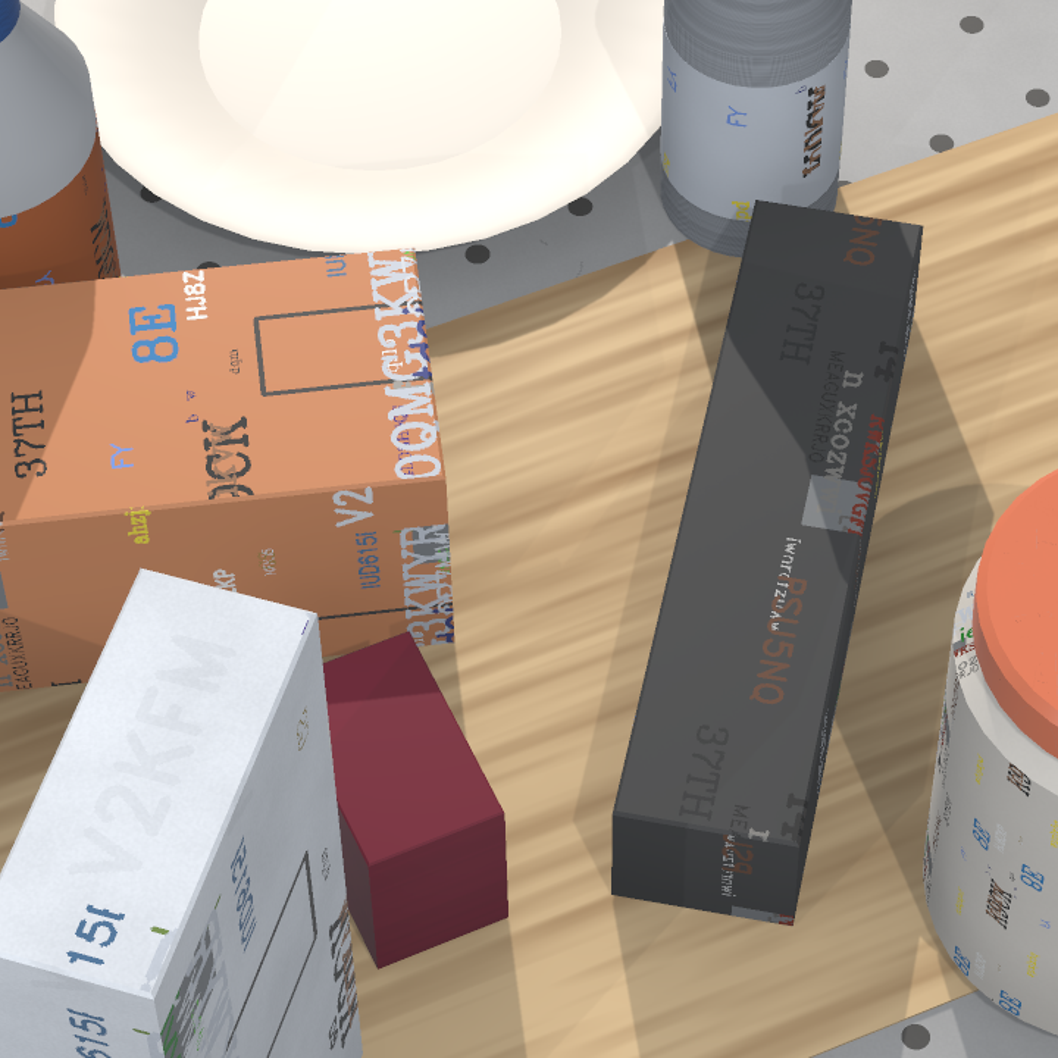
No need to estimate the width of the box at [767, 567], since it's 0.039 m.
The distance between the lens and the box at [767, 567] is 0.809 m.
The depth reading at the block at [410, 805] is 0.765 m.
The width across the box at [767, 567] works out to 0.039 m.
